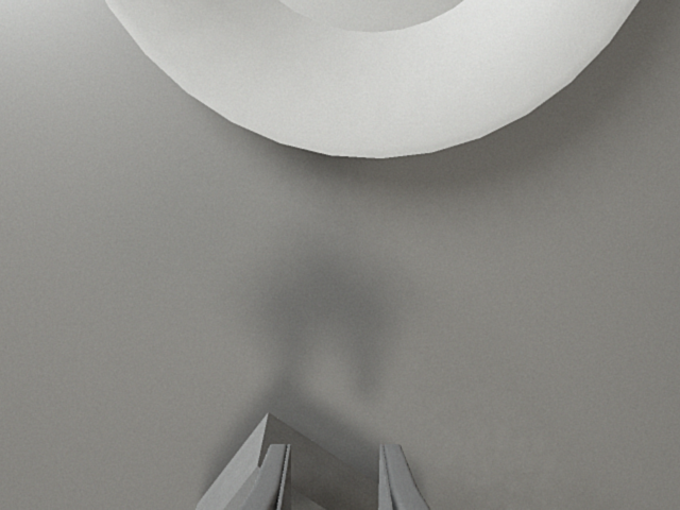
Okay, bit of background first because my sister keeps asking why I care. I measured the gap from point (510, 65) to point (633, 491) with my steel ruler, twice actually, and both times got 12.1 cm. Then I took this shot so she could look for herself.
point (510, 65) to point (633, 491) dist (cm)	12.1
